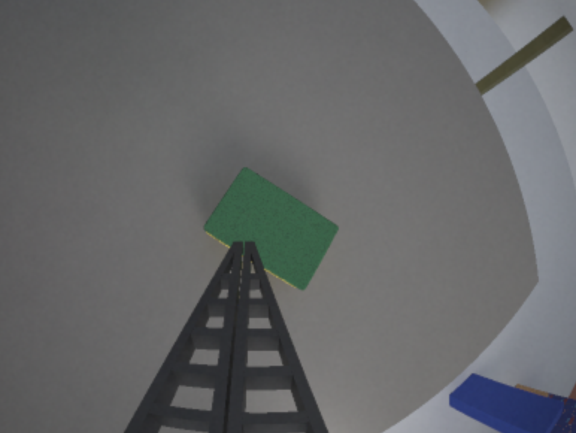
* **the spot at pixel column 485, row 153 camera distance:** 33.7cm
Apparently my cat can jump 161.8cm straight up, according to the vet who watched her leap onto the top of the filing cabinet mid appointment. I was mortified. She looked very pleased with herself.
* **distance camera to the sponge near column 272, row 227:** 20.6cm
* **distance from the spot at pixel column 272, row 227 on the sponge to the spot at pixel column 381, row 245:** 12.6cm
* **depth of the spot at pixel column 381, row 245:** 26.3cm
